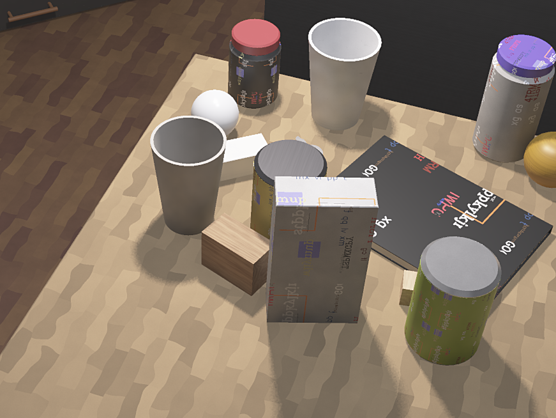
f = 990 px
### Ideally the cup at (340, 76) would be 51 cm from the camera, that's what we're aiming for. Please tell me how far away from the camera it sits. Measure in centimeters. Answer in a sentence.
Along the camera's viewing axis, the cup at (340, 76) is 113.1 centimetres out.

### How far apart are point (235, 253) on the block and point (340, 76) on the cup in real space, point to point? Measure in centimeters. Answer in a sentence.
Going straight from point (235, 253) on the block to point (340, 76) on the cup covers 26.9 centimetres.

